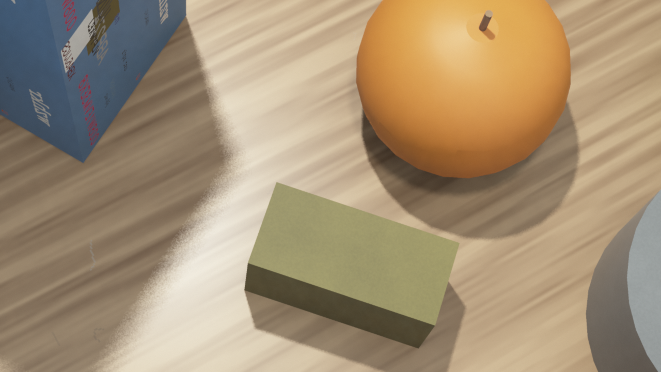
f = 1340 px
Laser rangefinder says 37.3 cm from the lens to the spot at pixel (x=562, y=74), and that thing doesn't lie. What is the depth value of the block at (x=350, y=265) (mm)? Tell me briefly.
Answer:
The block at (x=350, y=265) is at a depth of 366 millimetres.
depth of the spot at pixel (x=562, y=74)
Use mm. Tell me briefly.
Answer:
The camera is separated from the spot at pixel (x=562, y=74) by 373 millimetres.
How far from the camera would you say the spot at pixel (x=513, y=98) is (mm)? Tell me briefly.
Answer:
The camera sees the spot at pixel (x=513, y=98) at a depth of 362 millimetres.
